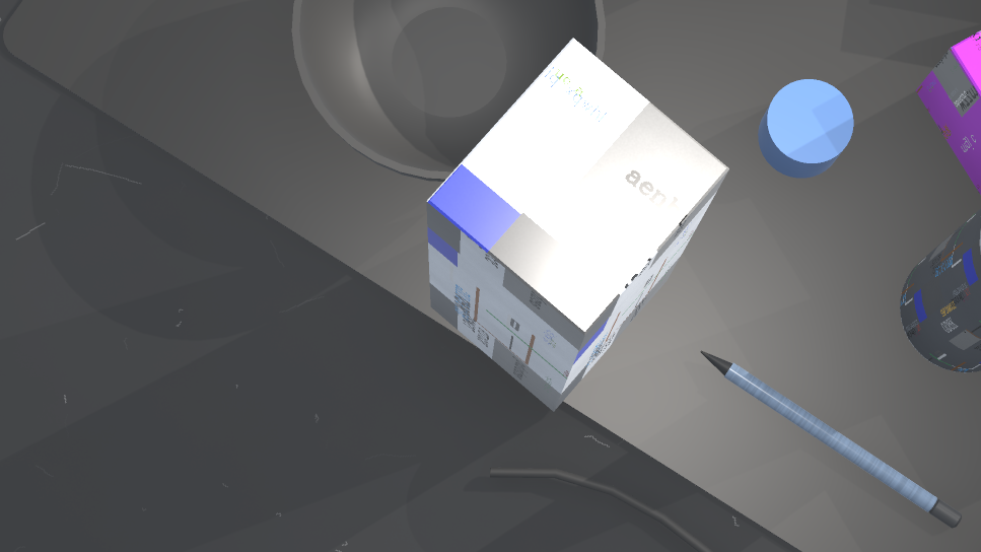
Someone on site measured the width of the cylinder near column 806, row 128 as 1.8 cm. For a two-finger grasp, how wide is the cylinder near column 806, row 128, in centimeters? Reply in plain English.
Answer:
The physical width of the cylinder near column 806, row 128 comes out to 1.8 cm.
